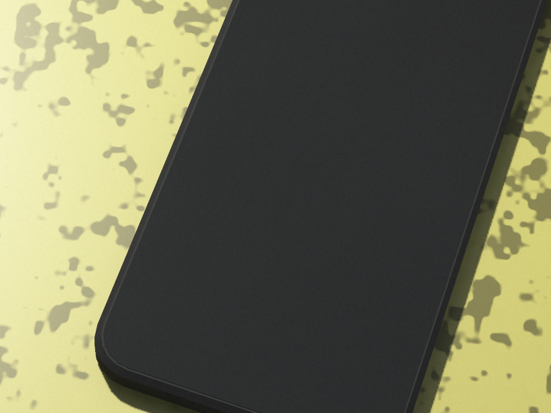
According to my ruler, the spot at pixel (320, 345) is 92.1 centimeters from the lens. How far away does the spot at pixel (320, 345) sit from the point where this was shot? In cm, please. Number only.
92.1
